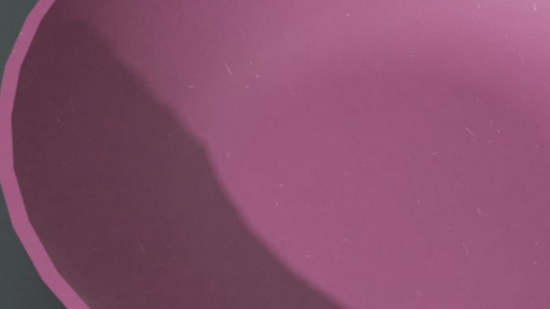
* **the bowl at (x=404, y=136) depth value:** 37 centimeters
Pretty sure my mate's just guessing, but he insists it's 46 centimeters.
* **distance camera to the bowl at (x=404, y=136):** 37 centimeters
